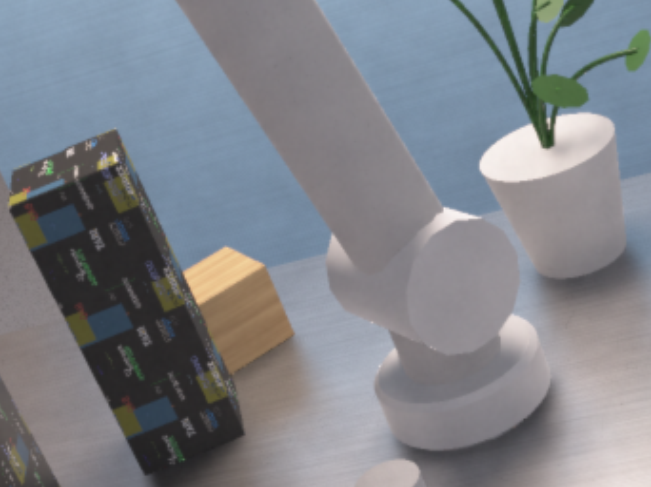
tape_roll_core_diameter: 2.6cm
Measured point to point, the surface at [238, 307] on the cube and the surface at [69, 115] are 49.1cm apart.
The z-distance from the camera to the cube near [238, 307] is 104.1cm.
